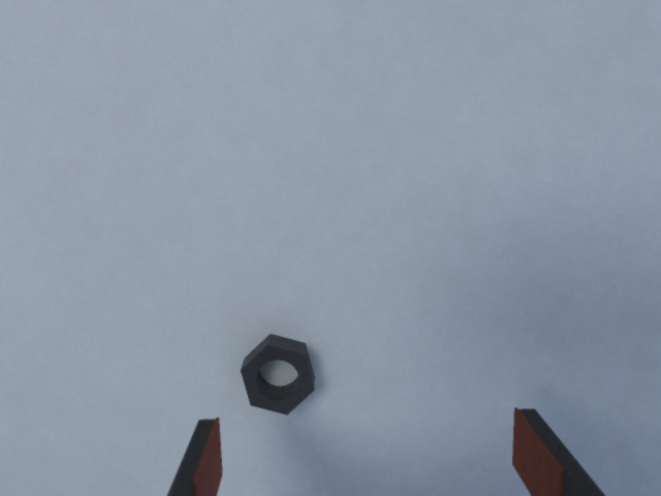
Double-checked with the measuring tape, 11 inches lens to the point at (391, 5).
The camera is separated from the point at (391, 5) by 11 inches.
